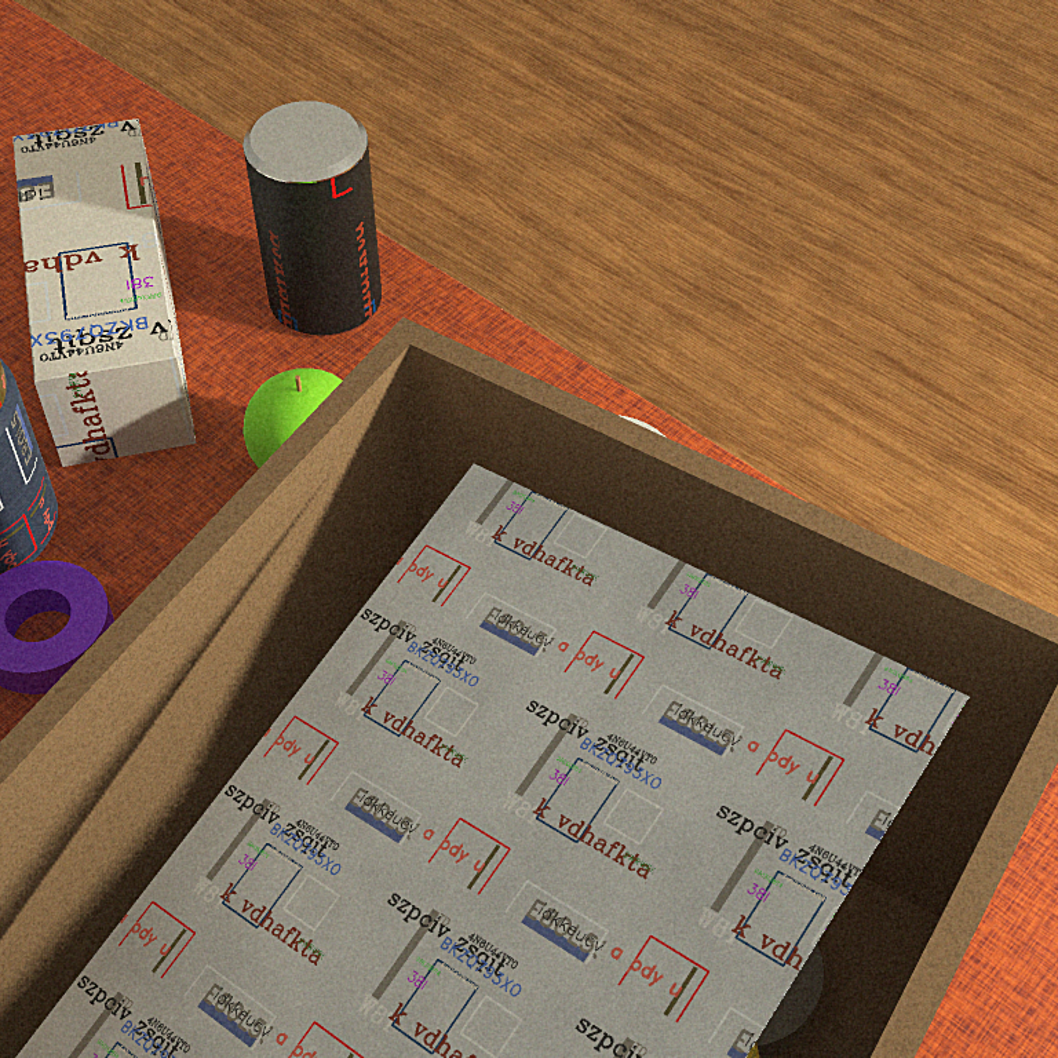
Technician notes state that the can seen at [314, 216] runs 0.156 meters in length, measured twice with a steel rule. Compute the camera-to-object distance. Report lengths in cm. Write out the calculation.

Real size = 15.6 cm (from the question)
Endpoints: (300, 103), (329, 335)
Size in the image = √((329 - 300)² + (335 - 103)²) = 234 px
Focal length ≈ 1690 px
Distance from the camera = focal length · real size / size in the image = 1690 · 15.6 / 234 = 112.7 cm
